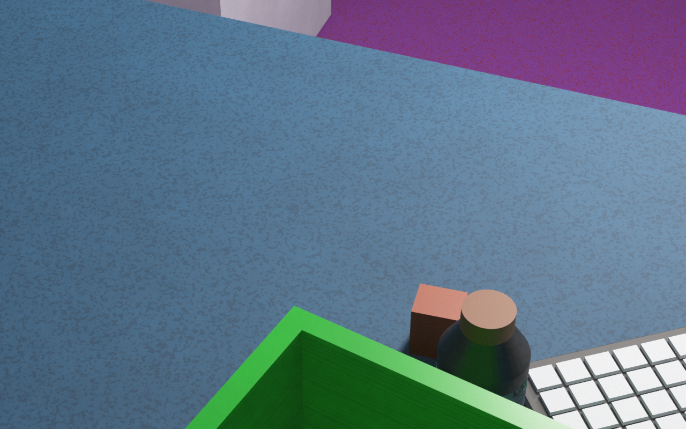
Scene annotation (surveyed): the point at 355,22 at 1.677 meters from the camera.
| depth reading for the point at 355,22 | 1.677 meters. |
